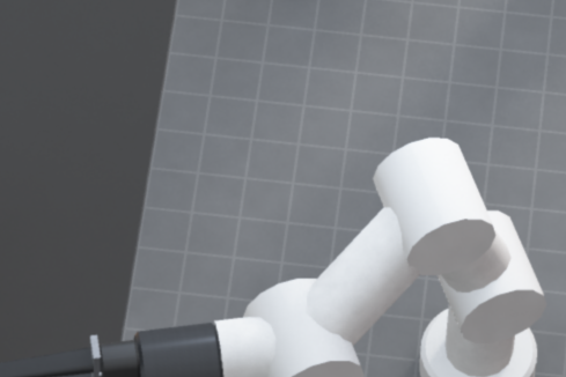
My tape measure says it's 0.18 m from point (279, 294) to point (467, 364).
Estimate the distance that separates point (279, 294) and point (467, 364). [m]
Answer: In the real scene, point (279, 294) and point (467, 364) are separated by 0.18 m, point to point.
